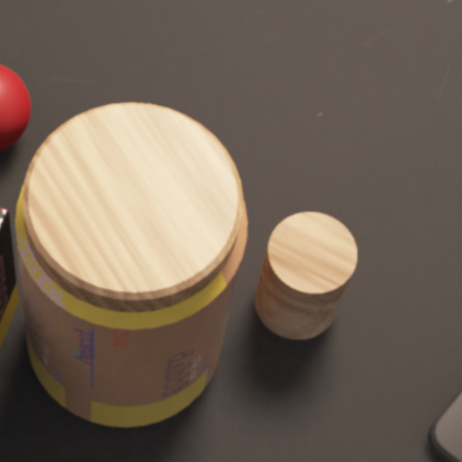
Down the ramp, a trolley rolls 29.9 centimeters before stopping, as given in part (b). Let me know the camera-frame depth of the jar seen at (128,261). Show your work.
Physical size ~ 7.8 cm
Edges: (17, 238), (233, 289)
Apparent size = sqrt((233 - 17)**2 + (289 - 238)**2) = 222 px
Focal length ~ 1460 px
Depth = focal length * physical size / apparent size = 1460 * 7.8 / 222 = 51.3 cm
